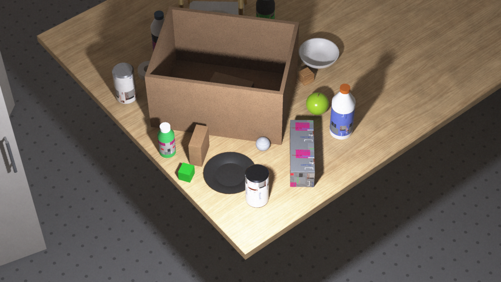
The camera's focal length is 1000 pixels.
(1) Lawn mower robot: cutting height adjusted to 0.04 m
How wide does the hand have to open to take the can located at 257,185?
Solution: 0.06 m
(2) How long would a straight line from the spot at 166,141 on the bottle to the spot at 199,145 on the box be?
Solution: 0.1 m
